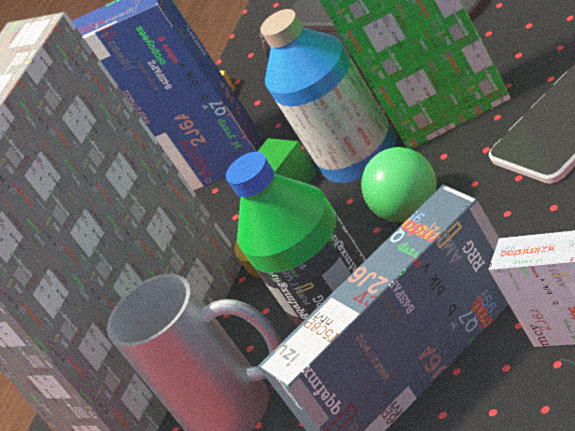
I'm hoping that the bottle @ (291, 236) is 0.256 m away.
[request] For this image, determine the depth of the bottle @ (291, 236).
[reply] about 1.097 m
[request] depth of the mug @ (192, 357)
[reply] about 1.12 m
